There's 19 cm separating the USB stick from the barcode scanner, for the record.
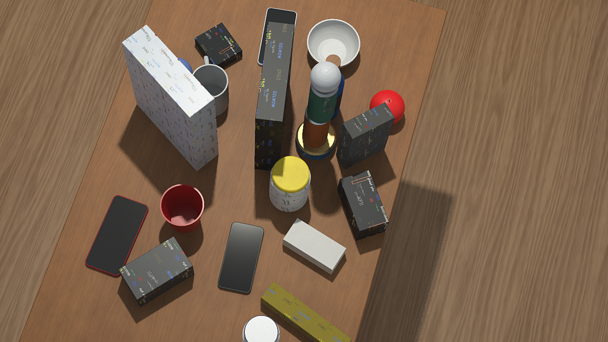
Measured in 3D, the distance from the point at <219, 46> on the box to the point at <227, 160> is 25 cm.
